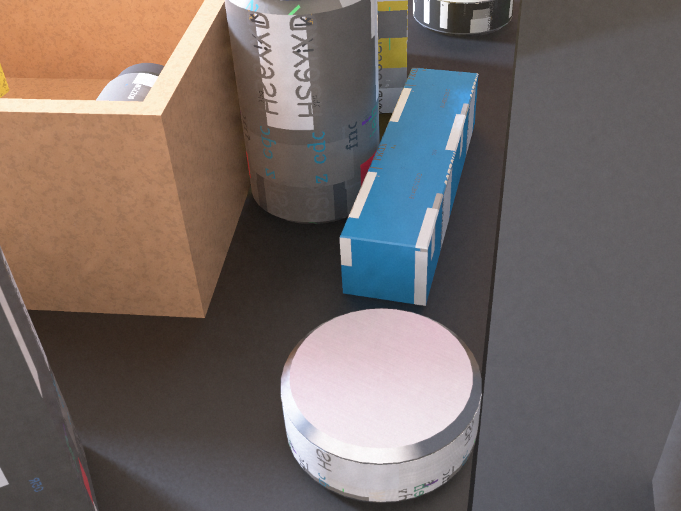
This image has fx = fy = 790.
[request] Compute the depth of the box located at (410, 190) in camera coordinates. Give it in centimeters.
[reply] about 42.5 centimeters
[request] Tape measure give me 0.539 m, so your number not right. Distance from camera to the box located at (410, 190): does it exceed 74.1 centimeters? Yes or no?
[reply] no
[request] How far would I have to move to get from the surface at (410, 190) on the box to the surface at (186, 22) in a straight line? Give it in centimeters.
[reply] about 32 centimeters
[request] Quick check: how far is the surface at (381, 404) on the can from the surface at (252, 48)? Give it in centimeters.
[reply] about 24.5 centimeters
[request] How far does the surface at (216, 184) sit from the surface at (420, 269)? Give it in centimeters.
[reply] about 15.1 centimeters
